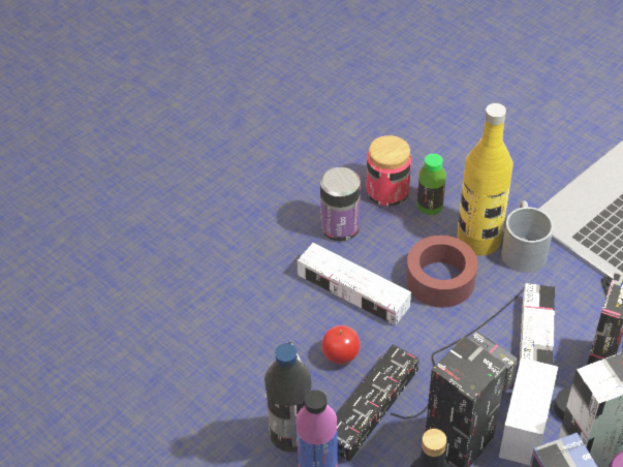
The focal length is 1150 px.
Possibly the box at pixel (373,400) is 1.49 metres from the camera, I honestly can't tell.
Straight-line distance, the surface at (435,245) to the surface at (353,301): 0.17 metres.
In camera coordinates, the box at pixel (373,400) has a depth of 1.72 metres.
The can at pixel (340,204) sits 1.89 metres from the camera.
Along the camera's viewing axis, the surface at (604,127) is 2.13 metres out.
